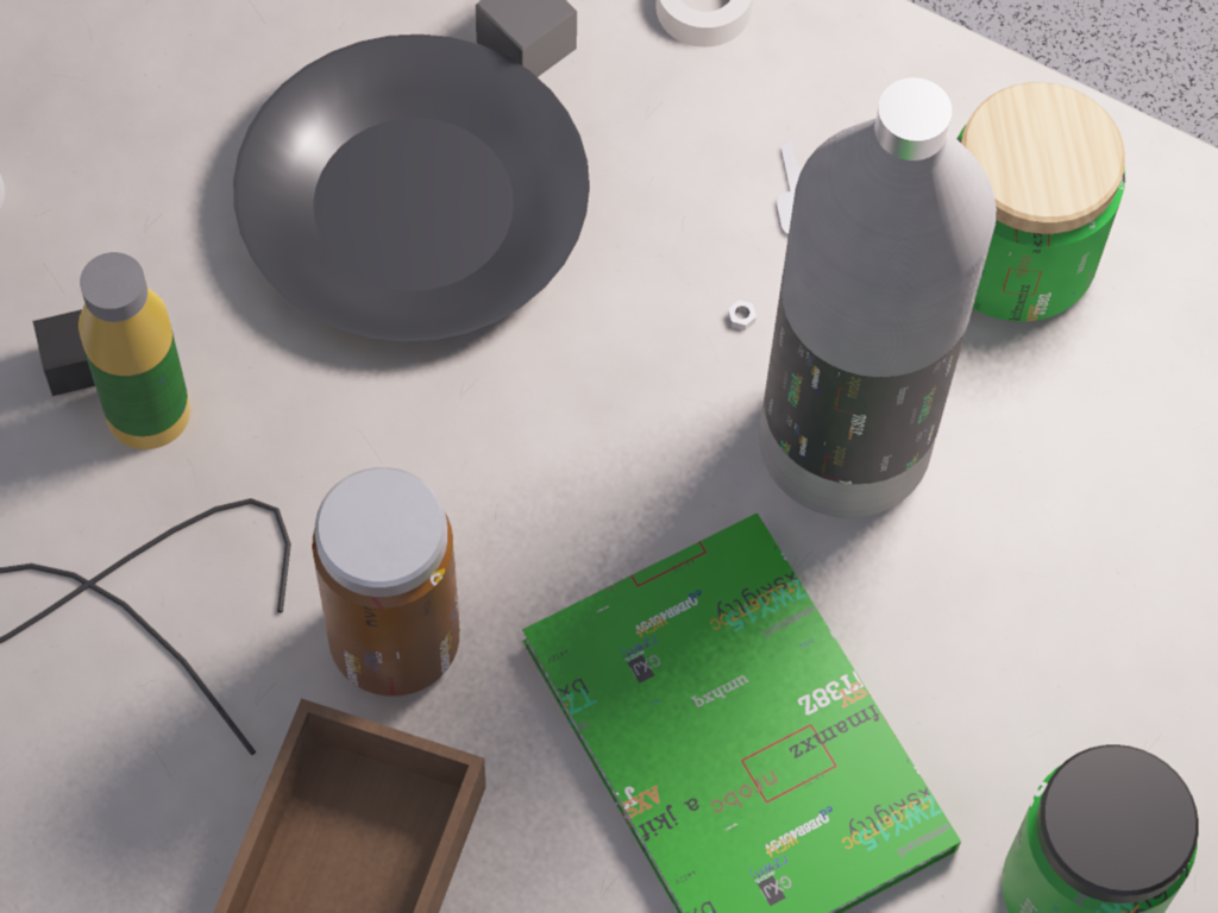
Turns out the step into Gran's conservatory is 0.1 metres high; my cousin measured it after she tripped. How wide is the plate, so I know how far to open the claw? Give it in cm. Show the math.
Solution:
Distance ≈ 151.9 cm
Edges: (233, 187), (589, 187)
Size in the image = 589 - 233 = 356 px
Focal length ≈ 2940 px
Real size = distance × size in the image / focal length = 151.9 × 356 / 2940 = 18.4 cm
